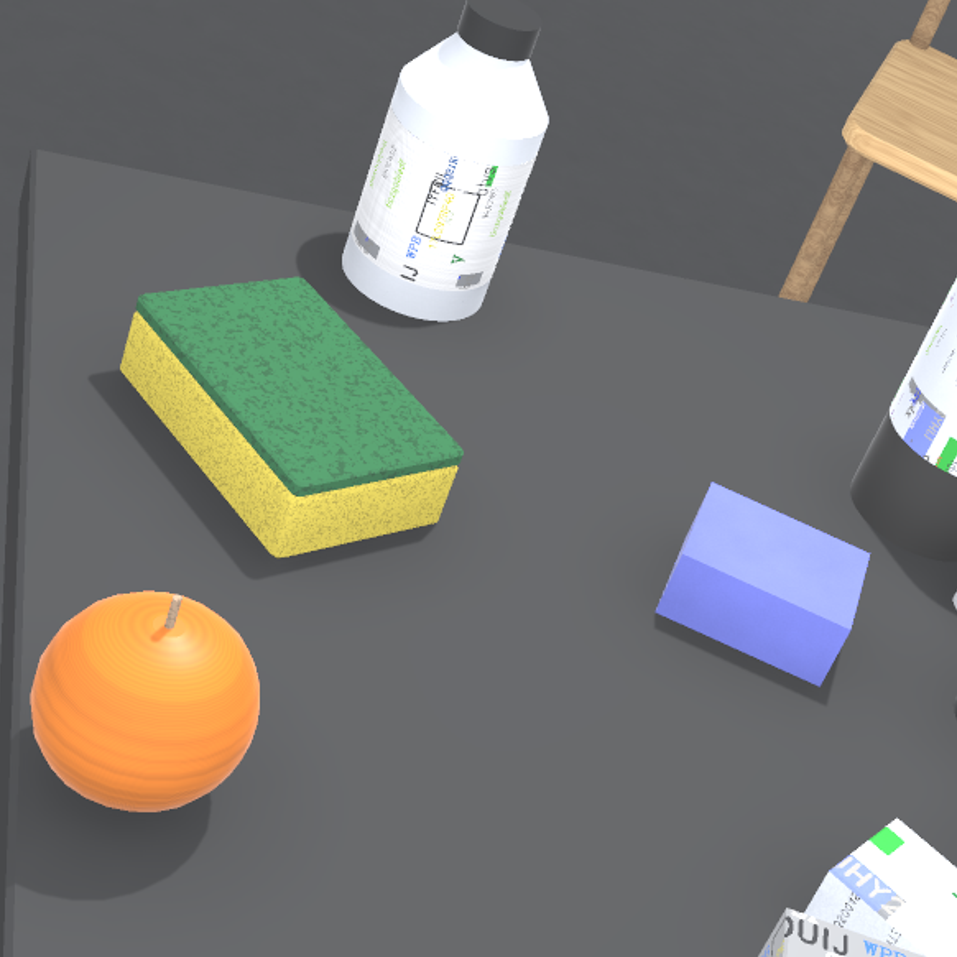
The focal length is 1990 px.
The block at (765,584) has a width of 6.4 cm.
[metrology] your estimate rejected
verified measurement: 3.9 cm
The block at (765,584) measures 3.9 cm across.
